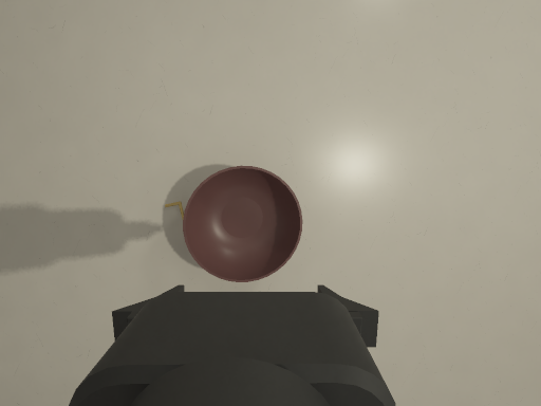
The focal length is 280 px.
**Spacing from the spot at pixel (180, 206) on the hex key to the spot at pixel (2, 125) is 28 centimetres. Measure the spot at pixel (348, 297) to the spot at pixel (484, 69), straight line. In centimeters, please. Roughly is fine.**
51 centimetres

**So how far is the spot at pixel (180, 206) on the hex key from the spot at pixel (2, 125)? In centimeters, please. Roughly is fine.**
28 centimetres

